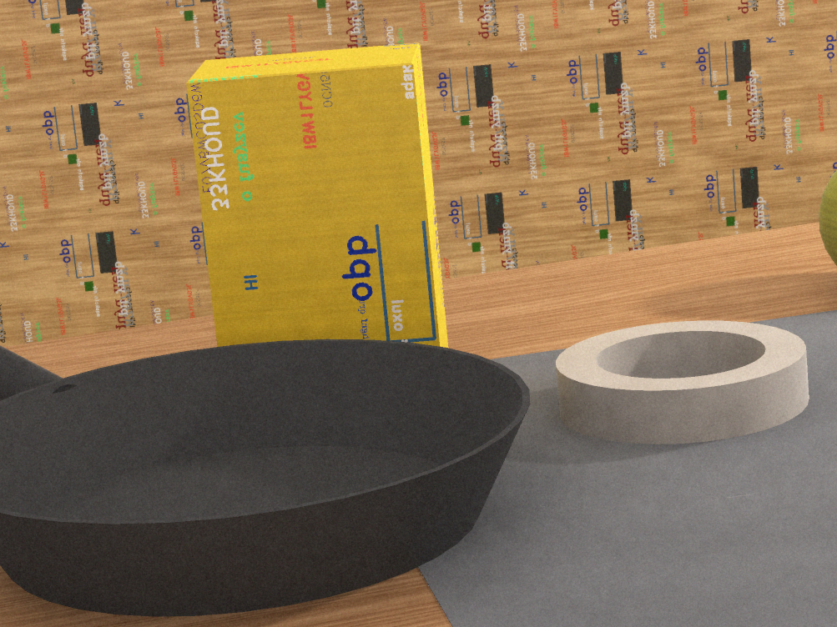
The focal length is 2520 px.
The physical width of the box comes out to 4.1 inches.
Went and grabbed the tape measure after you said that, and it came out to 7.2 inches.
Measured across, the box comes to 7.2 inches.
